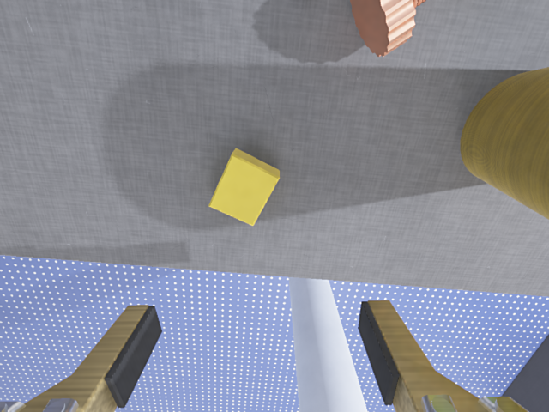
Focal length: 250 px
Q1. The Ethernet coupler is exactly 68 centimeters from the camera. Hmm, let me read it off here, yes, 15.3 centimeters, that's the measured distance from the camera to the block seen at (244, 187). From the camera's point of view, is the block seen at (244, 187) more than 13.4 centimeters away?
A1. yes

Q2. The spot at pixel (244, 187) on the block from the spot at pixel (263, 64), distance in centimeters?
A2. about 7.1 centimeters

